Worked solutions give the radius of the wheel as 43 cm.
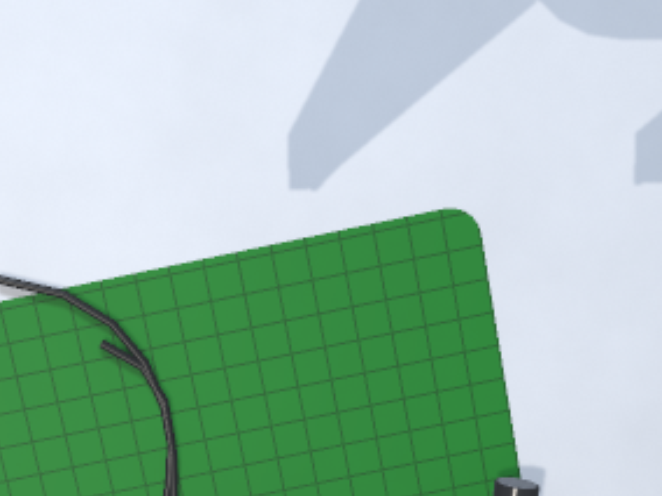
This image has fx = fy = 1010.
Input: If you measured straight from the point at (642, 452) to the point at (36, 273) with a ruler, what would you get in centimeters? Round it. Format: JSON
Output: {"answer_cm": 21}
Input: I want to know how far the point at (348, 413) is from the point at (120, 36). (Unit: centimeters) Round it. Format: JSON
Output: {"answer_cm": 14}
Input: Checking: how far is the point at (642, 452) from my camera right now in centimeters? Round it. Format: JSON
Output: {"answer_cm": 35}
